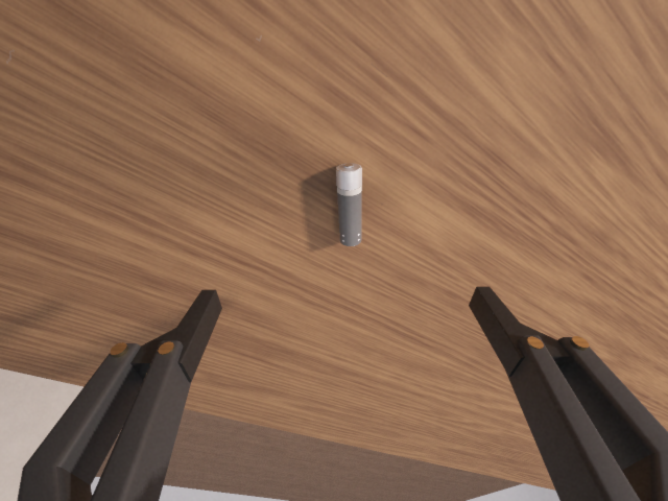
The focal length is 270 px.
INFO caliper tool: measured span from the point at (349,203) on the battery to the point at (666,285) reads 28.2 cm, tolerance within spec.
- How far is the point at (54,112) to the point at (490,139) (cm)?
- Approximately 23.1 cm.
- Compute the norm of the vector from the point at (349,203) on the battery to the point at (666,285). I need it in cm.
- 28.2 cm.
